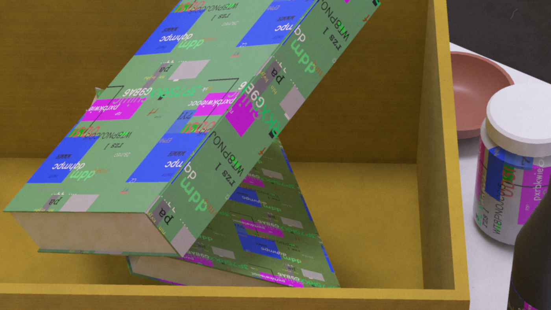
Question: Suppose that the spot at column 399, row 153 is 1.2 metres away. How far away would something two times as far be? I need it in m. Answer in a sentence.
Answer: Going by the figure you gave, it's 2.4 metres.

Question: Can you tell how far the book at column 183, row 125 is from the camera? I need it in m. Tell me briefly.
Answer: Depth: 0.987 metres.

